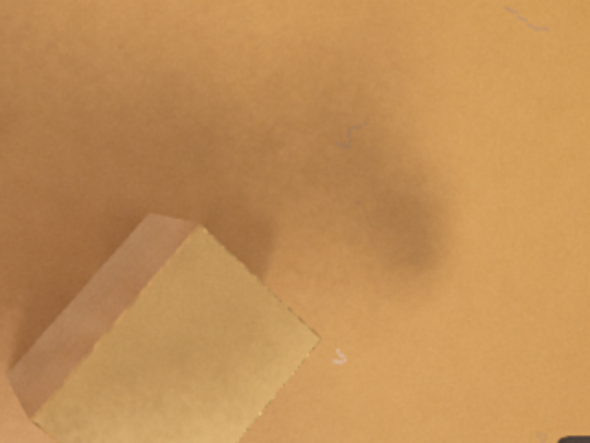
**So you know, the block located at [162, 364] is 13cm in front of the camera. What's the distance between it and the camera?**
13cm

